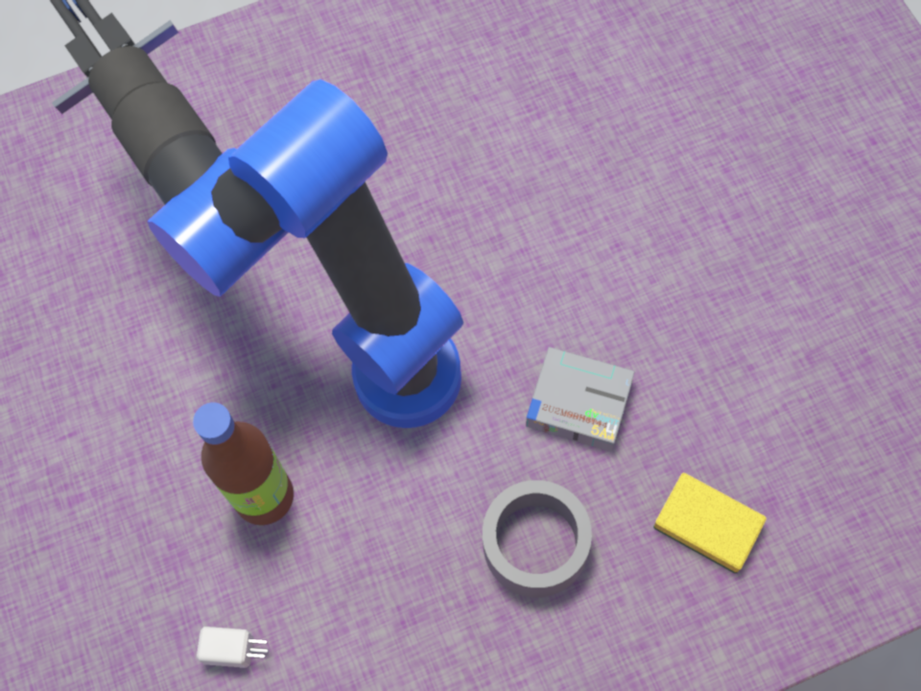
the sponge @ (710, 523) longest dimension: 87 millimeters
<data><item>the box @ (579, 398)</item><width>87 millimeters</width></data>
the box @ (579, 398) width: 87 millimeters
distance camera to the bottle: 1049 millimeters
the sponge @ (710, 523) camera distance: 1154 millimeters
